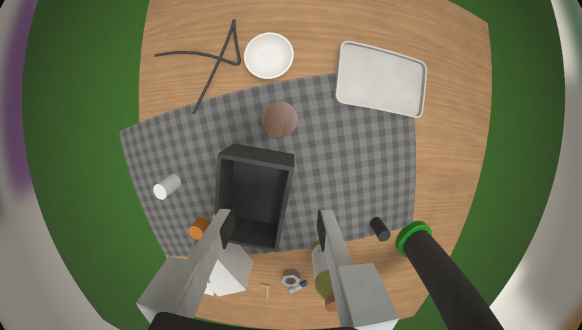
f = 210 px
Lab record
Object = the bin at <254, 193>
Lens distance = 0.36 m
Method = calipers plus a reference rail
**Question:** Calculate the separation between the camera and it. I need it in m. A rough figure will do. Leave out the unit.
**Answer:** 0.36

